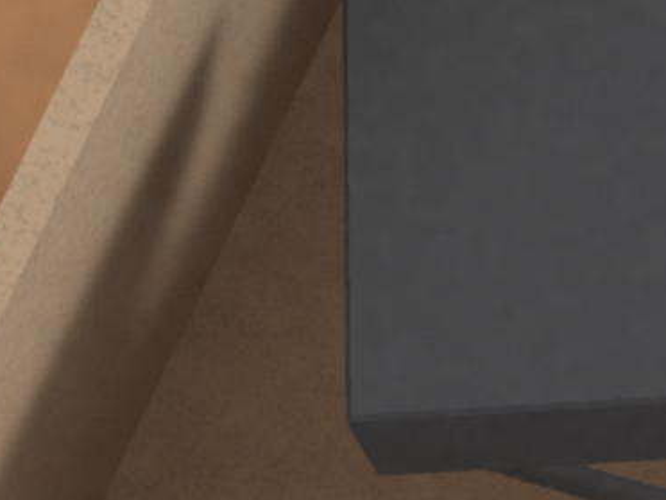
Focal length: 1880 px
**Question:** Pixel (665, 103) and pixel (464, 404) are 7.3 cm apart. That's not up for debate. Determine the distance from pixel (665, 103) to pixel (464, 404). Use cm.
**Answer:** 7.3 cm

